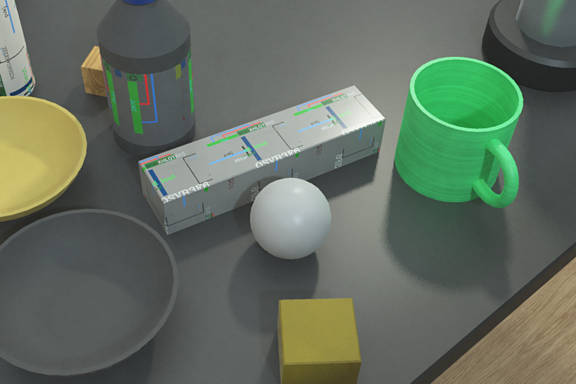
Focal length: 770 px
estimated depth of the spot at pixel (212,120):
0.64 m
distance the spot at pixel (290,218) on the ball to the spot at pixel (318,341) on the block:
0.09 m
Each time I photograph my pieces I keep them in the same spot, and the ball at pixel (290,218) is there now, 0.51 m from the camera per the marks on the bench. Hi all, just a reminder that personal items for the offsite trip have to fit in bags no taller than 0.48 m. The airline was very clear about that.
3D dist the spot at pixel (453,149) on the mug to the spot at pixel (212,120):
0.2 m
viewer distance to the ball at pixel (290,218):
0.51 m
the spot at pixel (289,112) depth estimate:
0.6 m
